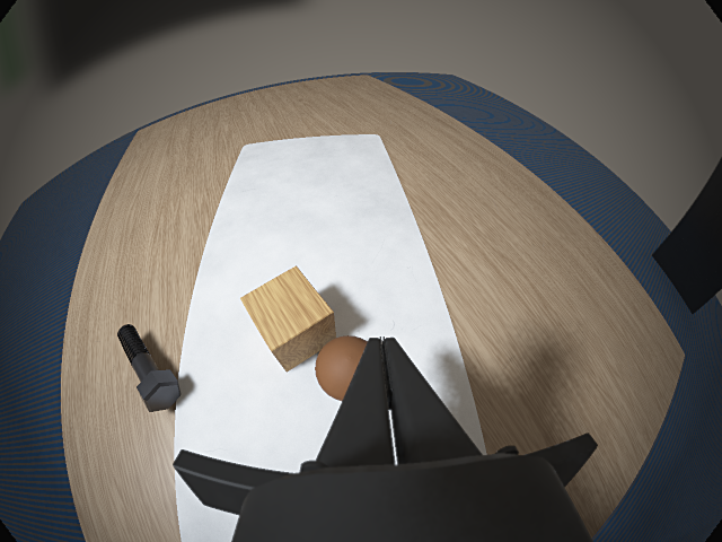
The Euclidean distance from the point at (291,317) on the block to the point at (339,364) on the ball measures 4 centimeters.
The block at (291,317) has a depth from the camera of 15.9 centimeters.
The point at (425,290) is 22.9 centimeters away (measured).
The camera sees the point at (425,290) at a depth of 22.9 centimeters.
